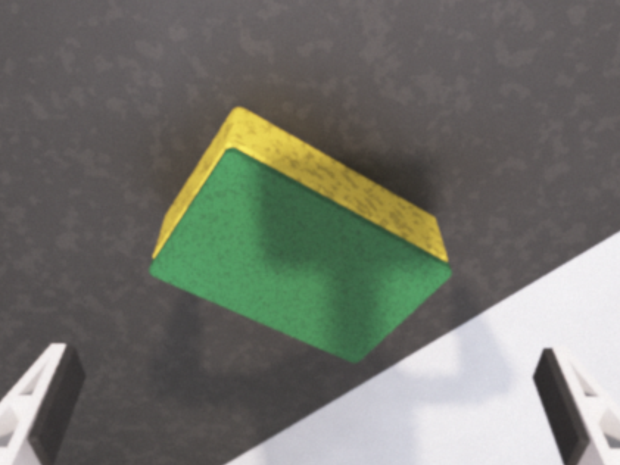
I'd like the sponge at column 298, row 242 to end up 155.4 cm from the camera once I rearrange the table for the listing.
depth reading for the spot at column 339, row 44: 20 cm.
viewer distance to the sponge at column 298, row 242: 20.8 cm.
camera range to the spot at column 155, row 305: 27.6 cm.
